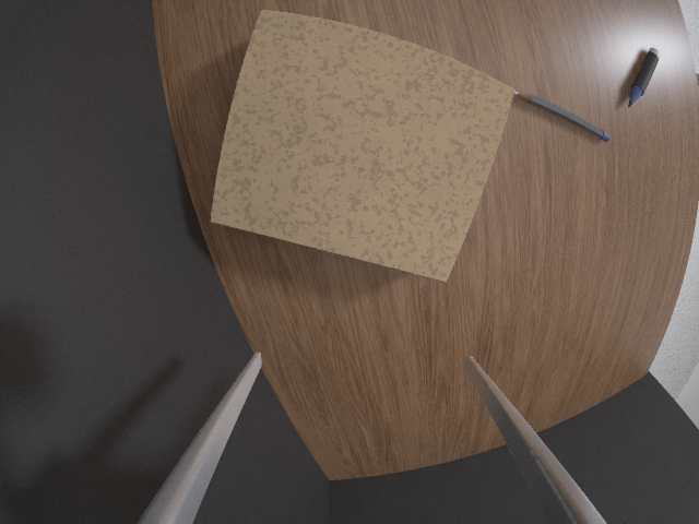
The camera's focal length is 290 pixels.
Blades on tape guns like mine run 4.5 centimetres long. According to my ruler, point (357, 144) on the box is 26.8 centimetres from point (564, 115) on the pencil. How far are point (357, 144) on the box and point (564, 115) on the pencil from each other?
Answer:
26.8 centimetres
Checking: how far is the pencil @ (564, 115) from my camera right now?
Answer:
approximately 26.3 centimetres
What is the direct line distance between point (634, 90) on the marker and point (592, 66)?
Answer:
approximately 9 centimetres
